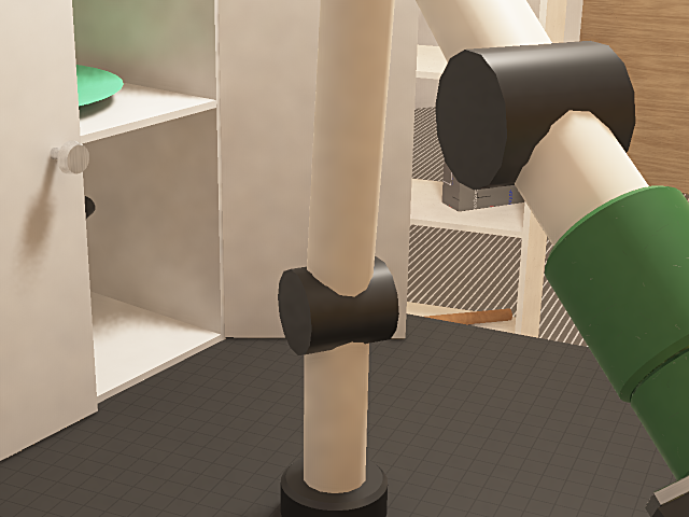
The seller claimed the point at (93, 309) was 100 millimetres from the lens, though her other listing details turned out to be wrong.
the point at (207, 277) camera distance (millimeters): 1198
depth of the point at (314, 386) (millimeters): 852
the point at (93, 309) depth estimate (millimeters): 1265
